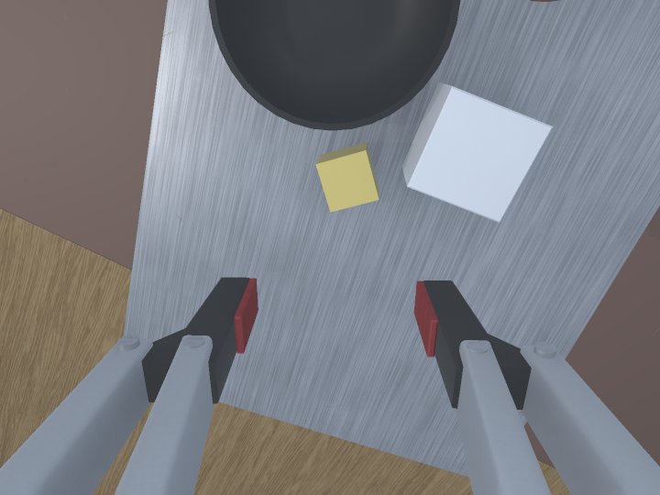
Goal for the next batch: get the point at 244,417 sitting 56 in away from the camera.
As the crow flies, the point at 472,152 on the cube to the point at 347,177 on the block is 2 in.
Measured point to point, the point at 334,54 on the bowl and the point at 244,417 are 51 in apart.
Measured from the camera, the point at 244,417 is 53 in away.
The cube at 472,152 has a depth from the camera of 7 in.
